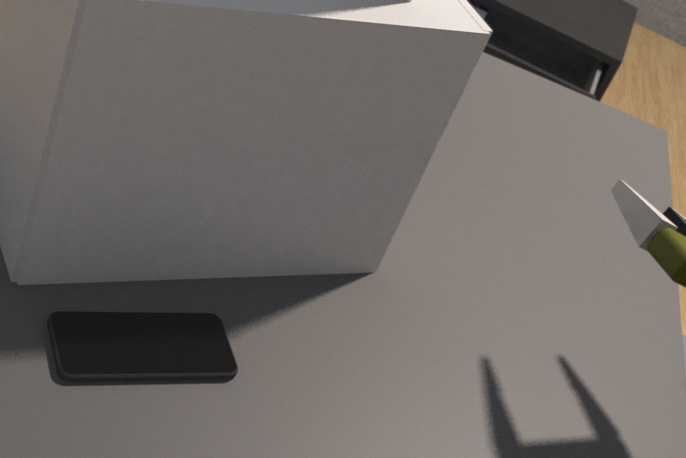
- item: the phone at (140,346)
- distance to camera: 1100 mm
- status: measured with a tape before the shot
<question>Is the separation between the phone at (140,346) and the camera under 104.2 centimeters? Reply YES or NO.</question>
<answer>NO</answer>
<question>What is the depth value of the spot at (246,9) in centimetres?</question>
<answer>100.9 centimeters</answer>
